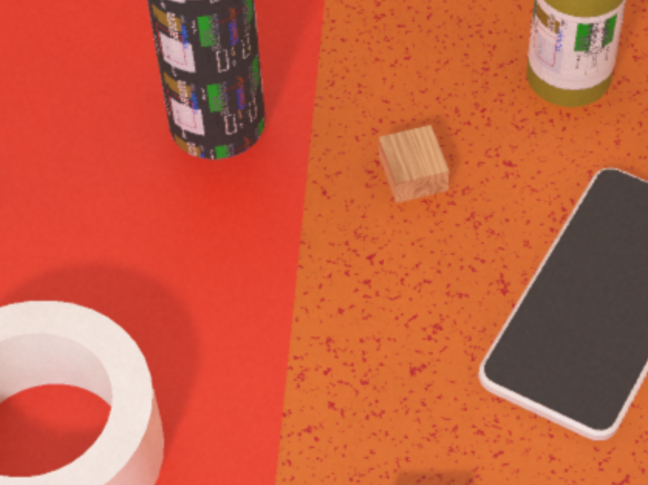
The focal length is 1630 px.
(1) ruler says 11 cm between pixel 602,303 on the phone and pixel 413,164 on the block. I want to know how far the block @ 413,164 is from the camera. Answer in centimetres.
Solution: 75.6 cm.
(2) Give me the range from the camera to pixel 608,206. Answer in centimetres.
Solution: 74.9 cm.
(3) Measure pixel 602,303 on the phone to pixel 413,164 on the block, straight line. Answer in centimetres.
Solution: 11 cm.
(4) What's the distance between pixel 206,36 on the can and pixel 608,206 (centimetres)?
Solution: 20.1 cm.
